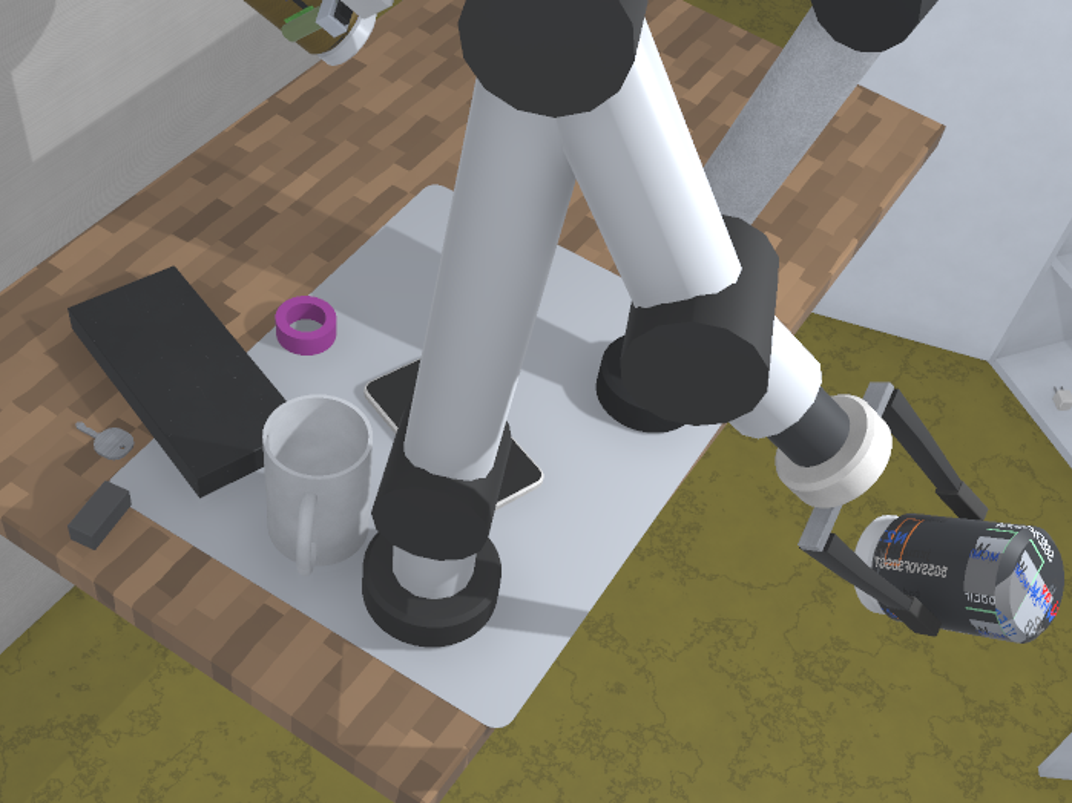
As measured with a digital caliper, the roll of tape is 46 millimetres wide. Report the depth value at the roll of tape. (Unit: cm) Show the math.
Real size ~ 4.6 cm (from the question)
Edge pixels: (276, 325), (335, 325)
Size in the image = 335 - 276 = 59 px
Focal length ~ 1350 px
Distance = focal length * real size / size in the image = 1350 * 4.6 / 59 = 105.3 cm
